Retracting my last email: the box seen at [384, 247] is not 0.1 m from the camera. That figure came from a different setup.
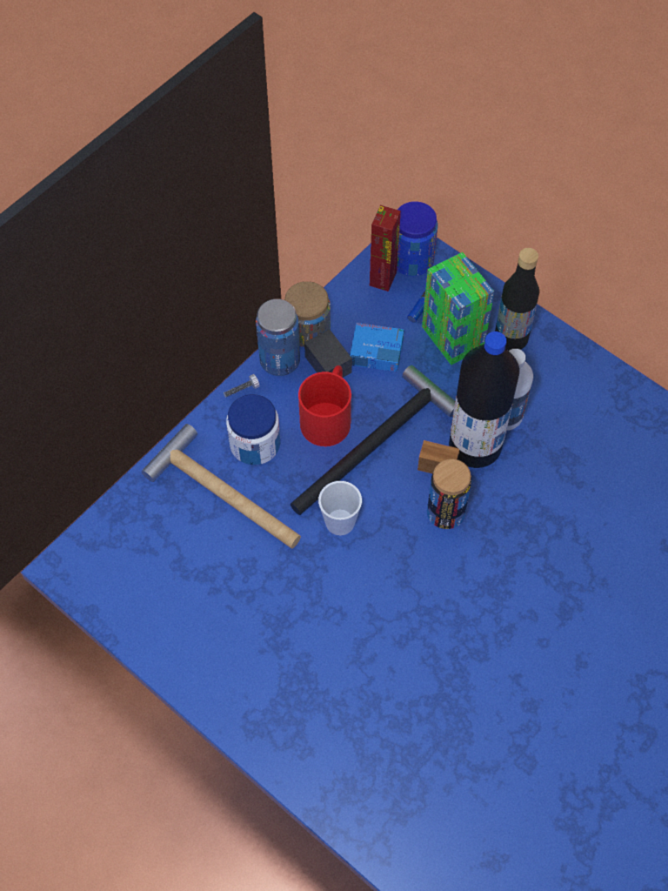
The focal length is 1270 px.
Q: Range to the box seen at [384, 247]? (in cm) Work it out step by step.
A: Physical span: about 4.7 cm
Endpoints: (371, 247), (398, 249)
Span in the image = sqrt((398 - 371)^2 + (249 - 247)^2) = 27 px
Distance = focal length * physical span / span in the image = 1270 * 4.7 / 27 = 221.1 cm
